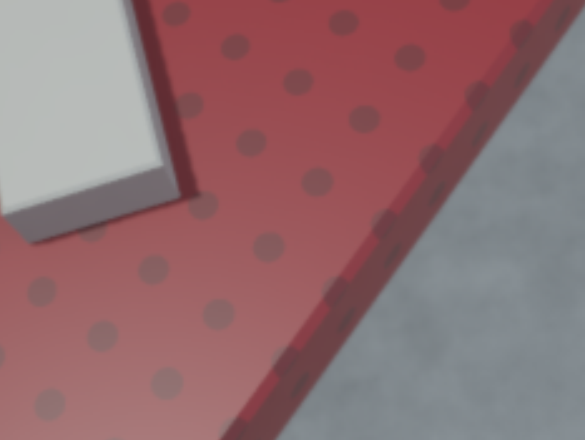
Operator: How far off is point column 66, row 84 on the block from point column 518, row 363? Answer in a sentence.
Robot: The segment joining point column 66, row 84 on the block and point column 518, row 363 has a length of 90.2 cm.
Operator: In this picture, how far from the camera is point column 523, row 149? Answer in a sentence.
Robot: Point column 523, row 149 sits 115.6 cm from the camera.
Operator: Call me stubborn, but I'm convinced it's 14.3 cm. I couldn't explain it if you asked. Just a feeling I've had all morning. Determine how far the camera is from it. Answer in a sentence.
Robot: The z-distance from the camera to point column 523, row 149 is 115.6 cm.
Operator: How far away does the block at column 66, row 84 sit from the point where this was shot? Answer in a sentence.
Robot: Relative to the camera, the block at column 66, row 84 sits at a depth of 22.3 cm.
